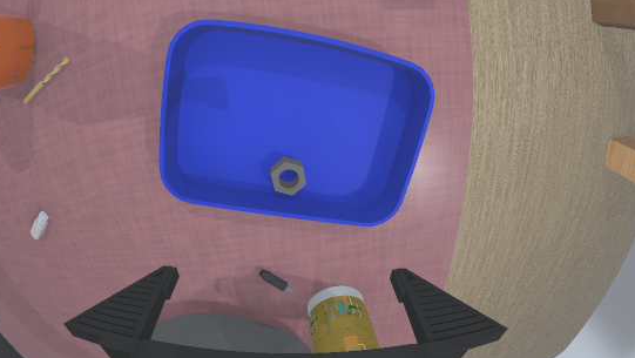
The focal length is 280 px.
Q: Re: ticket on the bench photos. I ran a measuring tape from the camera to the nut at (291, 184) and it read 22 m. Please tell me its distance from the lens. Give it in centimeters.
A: 22 m can't be right. It looks like about 22.4 centimetres.
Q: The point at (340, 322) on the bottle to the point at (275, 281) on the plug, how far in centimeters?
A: Around 7.8 centimetres, point to point.
